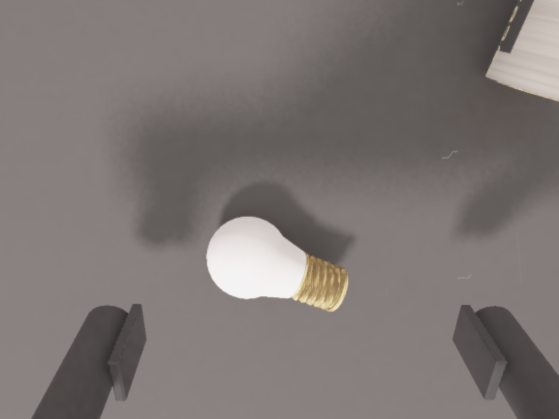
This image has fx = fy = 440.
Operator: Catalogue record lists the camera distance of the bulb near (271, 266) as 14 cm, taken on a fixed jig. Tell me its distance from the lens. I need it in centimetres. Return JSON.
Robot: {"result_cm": 14}
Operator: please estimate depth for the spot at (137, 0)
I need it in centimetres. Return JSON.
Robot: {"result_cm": 12.5}
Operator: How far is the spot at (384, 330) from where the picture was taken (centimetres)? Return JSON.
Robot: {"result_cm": 18.9}
